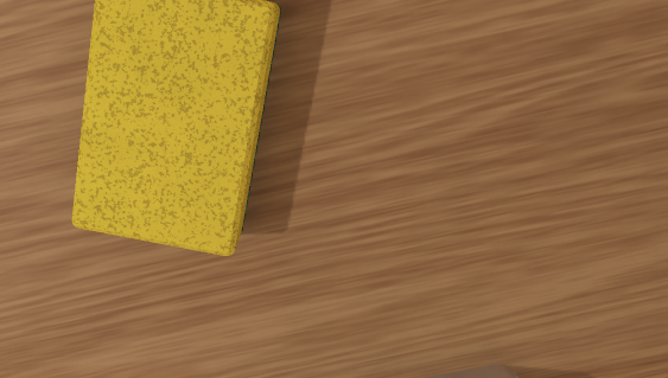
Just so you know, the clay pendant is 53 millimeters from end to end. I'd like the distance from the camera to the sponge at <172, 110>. Approximately 258 millimeters.
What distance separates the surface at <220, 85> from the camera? Approximately 256 millimeters.
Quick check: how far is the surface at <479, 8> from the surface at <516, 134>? Approximately 52 millimeters.
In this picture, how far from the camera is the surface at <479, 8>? Approximately 277 millimeters.
